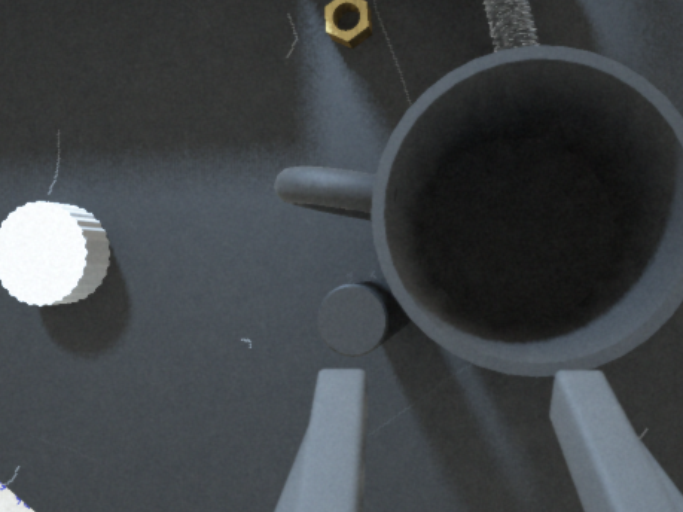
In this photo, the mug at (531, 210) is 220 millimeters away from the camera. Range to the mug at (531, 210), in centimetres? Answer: 22 cm.
